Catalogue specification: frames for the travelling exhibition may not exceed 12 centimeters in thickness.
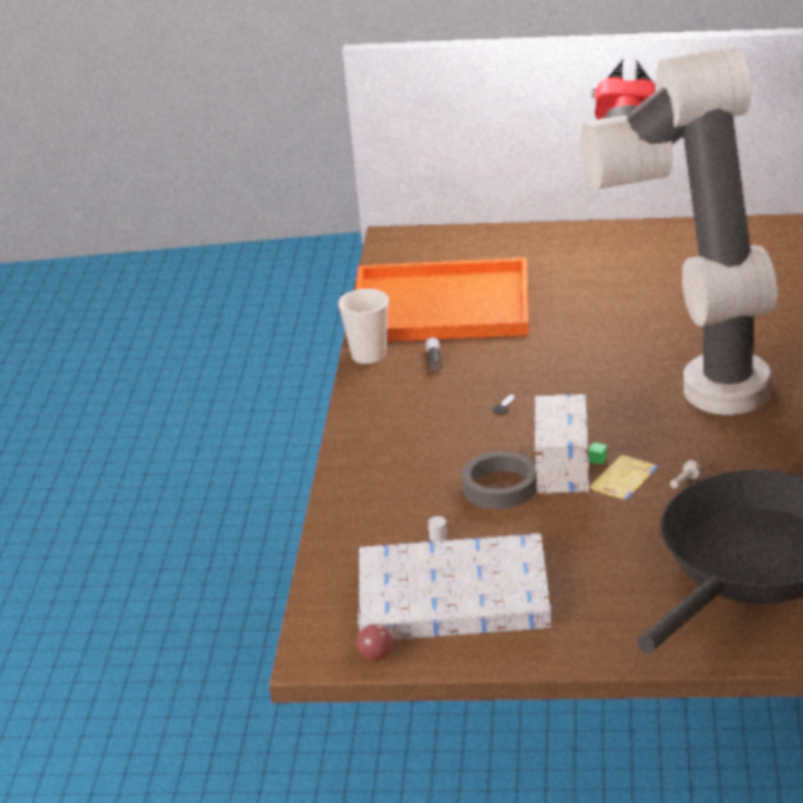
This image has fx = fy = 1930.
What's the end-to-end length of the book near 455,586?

around 22 centimeters

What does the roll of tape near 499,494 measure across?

around 9 centimeters

